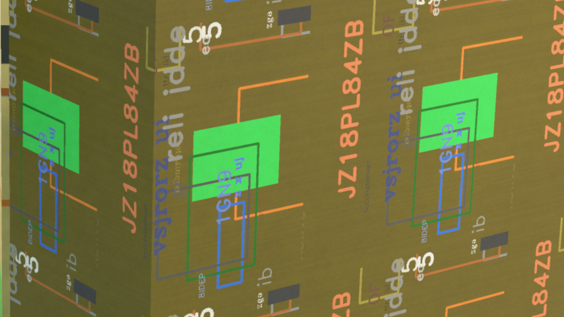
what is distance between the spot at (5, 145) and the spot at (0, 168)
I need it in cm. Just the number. 1.3
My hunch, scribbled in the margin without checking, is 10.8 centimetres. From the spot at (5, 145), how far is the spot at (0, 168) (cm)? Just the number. 1.3
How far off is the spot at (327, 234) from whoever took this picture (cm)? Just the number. 47.1
